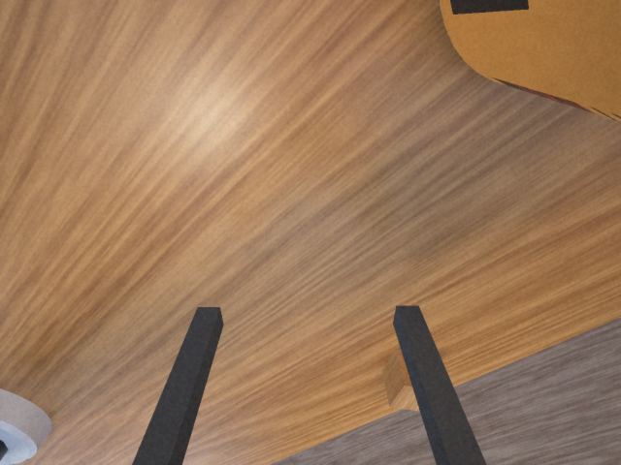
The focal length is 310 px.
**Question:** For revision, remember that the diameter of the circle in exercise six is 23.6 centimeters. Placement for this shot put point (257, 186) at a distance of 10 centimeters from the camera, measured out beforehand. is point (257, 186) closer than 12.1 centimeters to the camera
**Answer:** Yep

